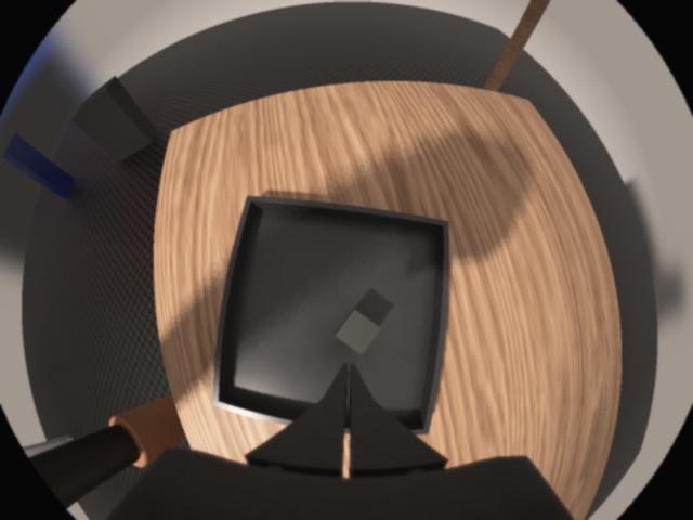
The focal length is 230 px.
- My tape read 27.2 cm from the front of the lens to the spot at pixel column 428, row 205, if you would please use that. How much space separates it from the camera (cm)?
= 27.2
